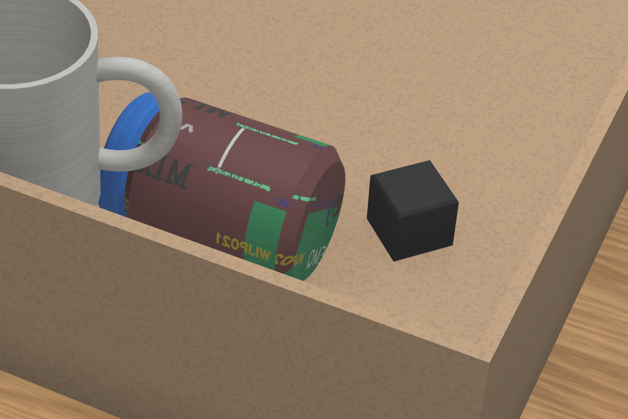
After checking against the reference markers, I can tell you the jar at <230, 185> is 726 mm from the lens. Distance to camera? 726 mm
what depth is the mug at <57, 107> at ~671 mm
